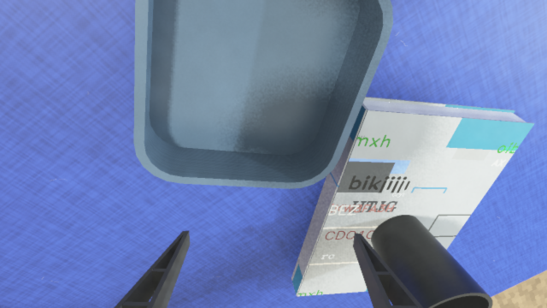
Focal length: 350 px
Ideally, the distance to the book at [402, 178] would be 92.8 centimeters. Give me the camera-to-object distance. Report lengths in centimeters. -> That's 27.1 centimeters.
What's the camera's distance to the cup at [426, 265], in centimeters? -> Around 25.1 centimeters.
